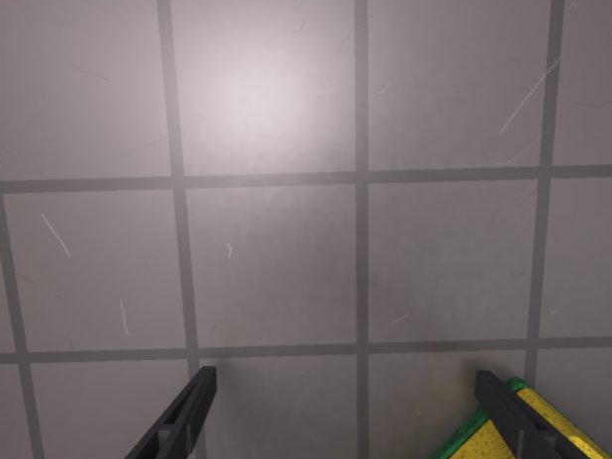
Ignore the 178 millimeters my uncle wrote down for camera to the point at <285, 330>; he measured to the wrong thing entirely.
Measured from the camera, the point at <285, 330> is 136 millimeters away.
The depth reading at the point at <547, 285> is 133 millimeters.
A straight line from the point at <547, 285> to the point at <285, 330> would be 91 millimeters long.
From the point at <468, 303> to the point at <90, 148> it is 134 millimeters.
